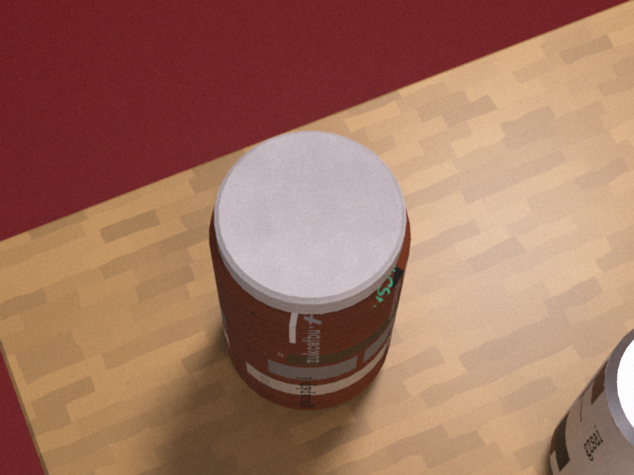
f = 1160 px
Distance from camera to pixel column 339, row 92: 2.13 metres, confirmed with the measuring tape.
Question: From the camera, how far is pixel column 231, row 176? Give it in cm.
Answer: Approximately 62.1 cm.

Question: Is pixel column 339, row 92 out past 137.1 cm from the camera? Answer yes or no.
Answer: Yes.

